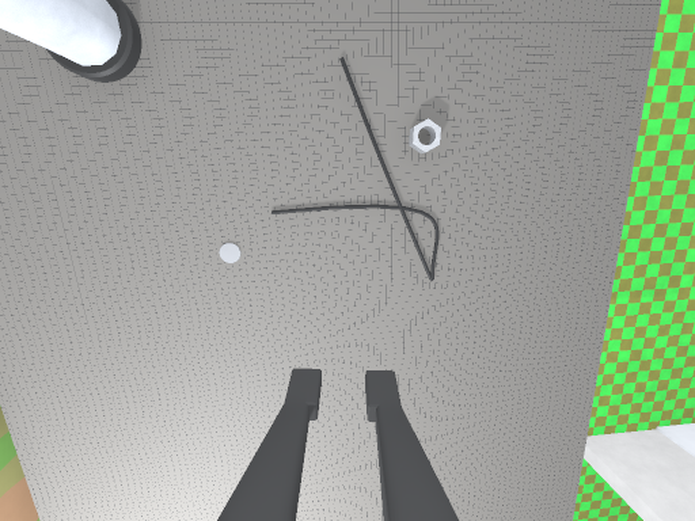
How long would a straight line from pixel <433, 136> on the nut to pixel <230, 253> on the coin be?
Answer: 0.284 m.
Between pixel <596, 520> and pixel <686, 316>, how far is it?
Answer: 1.165 m.
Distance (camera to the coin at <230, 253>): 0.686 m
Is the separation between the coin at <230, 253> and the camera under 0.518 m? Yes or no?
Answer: No.
